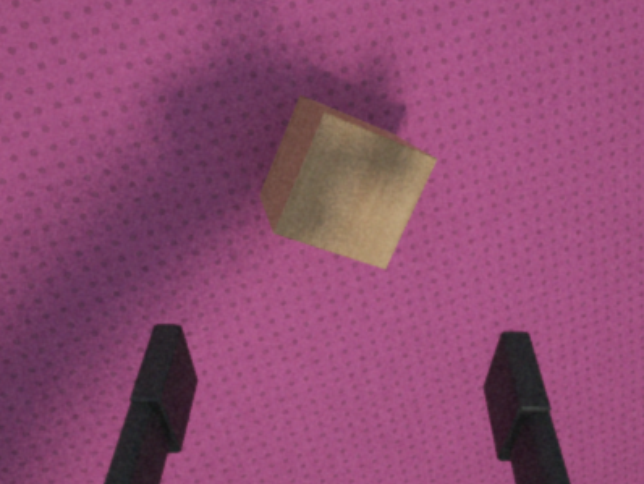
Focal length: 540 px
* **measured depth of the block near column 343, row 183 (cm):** 23.1
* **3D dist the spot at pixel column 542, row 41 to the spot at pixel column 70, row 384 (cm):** 31.3
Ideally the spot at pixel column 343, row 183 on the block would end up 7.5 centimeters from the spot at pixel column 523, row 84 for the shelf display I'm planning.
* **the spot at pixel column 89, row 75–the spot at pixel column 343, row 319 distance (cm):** 18.6
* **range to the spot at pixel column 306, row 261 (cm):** 30.3
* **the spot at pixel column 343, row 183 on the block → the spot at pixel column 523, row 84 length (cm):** 13.3
